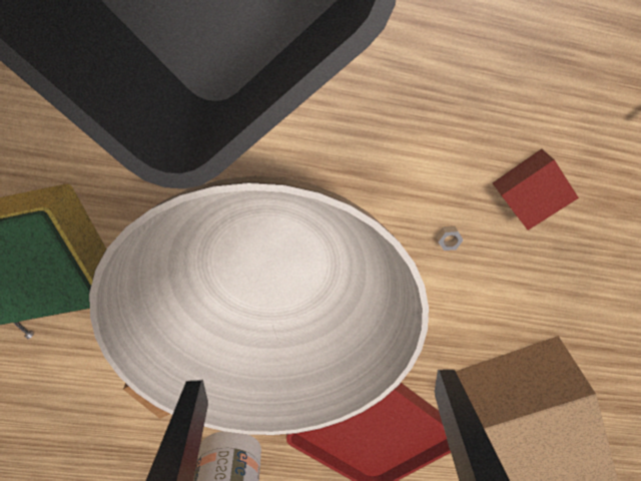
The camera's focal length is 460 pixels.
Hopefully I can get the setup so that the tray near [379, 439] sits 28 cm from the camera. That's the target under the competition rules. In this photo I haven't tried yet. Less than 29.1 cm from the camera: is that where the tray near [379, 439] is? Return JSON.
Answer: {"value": false}
